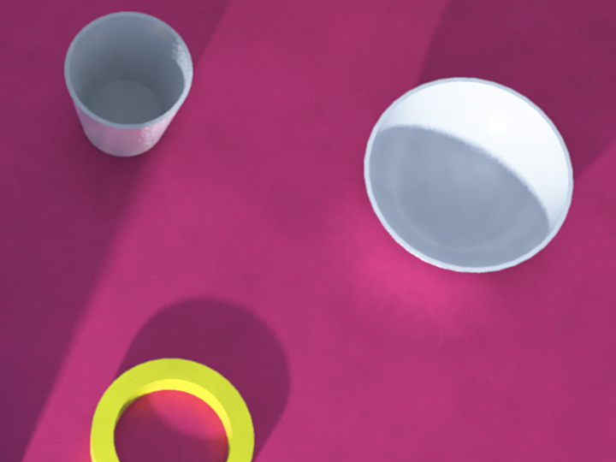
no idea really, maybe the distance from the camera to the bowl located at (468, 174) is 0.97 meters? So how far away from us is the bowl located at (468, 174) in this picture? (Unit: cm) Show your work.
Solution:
Real size ≈ 13.6 cm
Endpoints: (364, 174), (571, 174)
Apparent size = 571 - 364 = 207 px
Focal length ≈ 1910 px
Depth = focal length · real size / apparent size = 1910 · 13.6 / 207 = 125.5 cm
